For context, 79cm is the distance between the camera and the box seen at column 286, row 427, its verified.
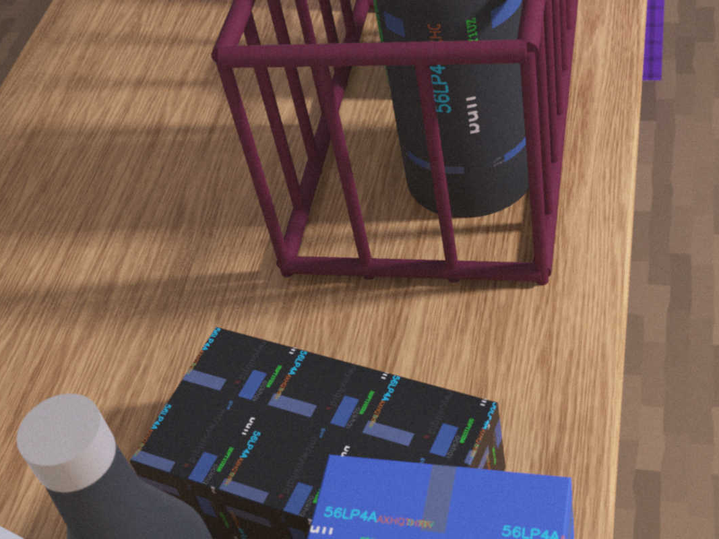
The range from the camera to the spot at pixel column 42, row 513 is 87cm.
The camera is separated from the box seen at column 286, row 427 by 79cm.
